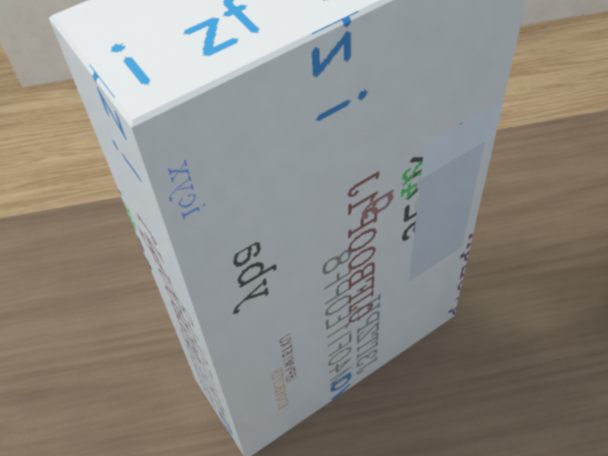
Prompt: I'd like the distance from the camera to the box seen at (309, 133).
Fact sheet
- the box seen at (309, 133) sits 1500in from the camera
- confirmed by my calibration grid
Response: 1500in can't be right. It looks like about 6in.

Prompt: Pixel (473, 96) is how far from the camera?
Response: It's about 7.2in away.

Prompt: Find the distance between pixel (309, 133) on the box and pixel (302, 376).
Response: It's about 4.3in.

